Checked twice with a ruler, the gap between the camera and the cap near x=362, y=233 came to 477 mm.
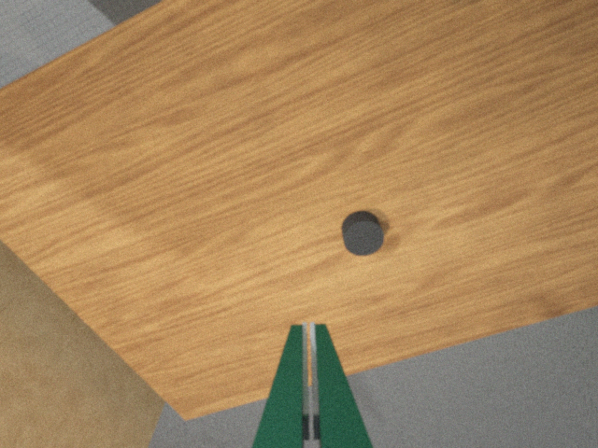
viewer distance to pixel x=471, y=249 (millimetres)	527
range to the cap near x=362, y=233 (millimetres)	477
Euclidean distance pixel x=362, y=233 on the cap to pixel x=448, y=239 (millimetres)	151
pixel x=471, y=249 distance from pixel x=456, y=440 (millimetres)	2143
